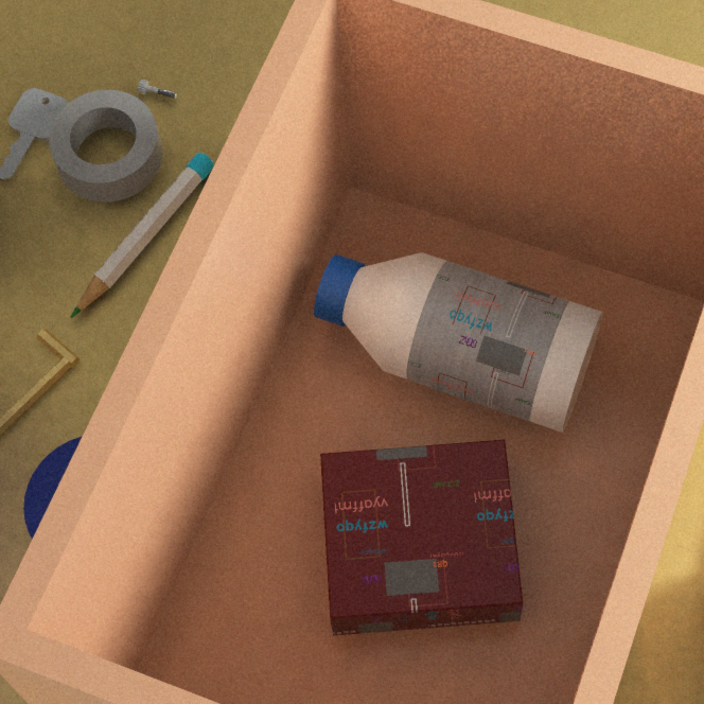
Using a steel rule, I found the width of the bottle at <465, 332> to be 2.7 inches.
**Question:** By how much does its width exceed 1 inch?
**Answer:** 1.7 inches

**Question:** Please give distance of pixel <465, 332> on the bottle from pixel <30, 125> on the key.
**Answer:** About 12.7 inches

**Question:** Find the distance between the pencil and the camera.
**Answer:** About 40.6 inches

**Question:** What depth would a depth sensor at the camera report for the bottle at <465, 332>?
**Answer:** About 36.8 inches

